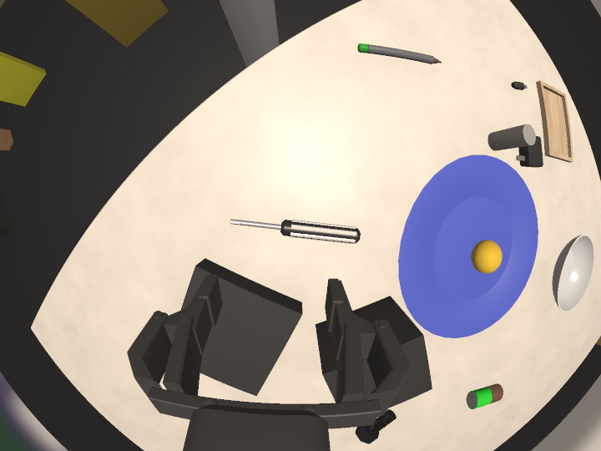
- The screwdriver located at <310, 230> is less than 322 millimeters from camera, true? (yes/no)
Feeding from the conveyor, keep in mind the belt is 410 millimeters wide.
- yes
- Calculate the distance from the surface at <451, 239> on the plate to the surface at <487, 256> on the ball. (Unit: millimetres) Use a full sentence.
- As the crow flies, the surface at <451, 239> on the plate to the surface at <487, 256> on the ball is 49 millimeters.
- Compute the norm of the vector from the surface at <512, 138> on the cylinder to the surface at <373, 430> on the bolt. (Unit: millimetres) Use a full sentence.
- As the crow flies, the surface at <512, 138> on the cylinder to the surface at <373, 430> on the bolt is 421 millimeters.
